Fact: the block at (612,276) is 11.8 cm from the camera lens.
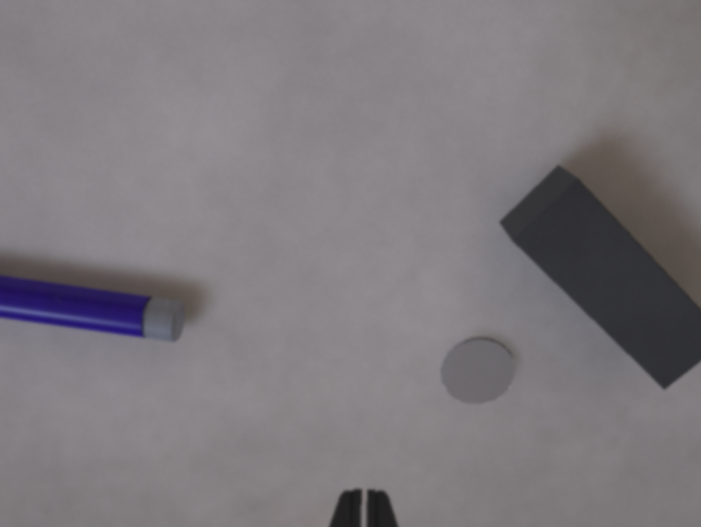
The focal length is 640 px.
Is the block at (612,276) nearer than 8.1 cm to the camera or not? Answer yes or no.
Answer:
no
